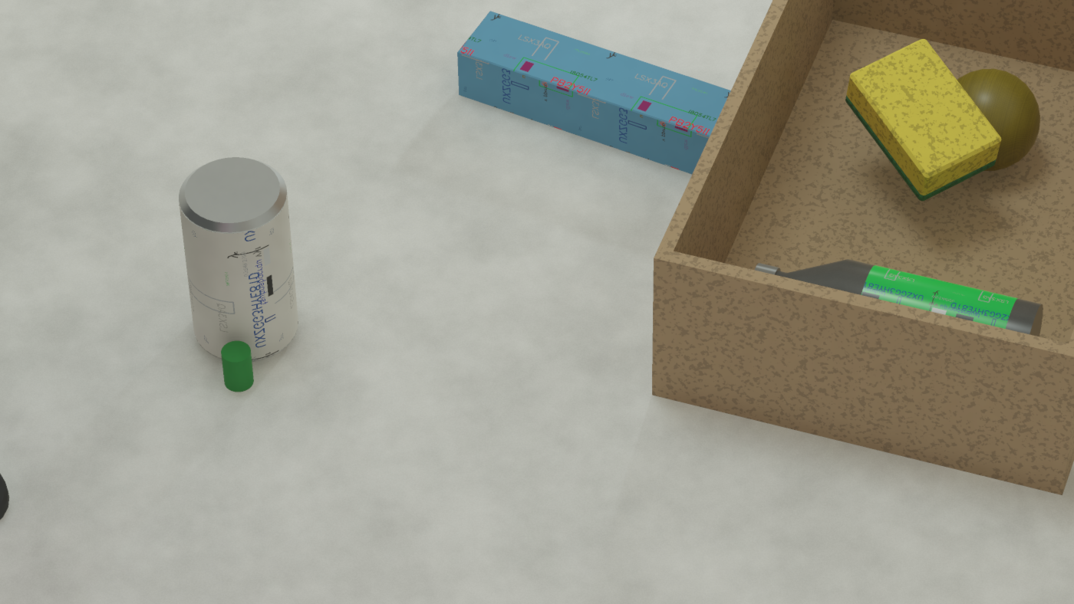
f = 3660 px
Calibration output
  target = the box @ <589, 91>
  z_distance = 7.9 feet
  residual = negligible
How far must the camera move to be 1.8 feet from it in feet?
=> That would be 6.1 feet.
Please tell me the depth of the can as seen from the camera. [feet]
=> The depth is 7.3 feet.
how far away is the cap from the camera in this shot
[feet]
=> It's 7.4 feet away.
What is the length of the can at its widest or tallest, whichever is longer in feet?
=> 0.4 feet.
